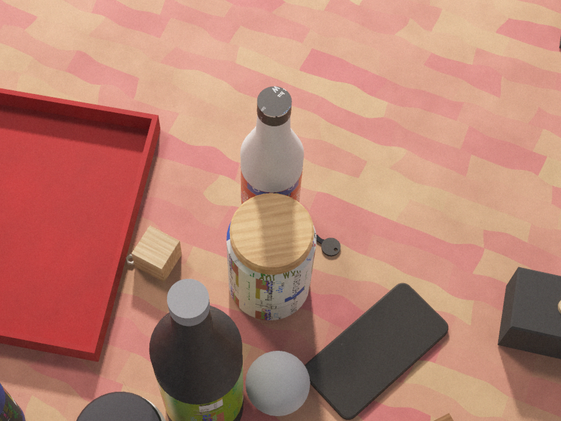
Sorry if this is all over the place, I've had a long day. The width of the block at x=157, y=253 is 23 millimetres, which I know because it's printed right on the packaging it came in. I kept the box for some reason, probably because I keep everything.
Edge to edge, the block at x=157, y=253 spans 23 millimetres.
